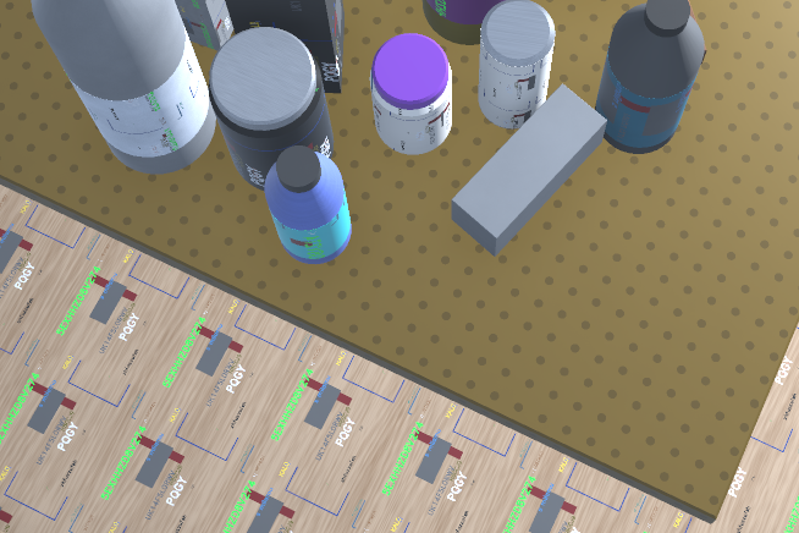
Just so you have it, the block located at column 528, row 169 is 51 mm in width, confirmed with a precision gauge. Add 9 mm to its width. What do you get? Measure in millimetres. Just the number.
60
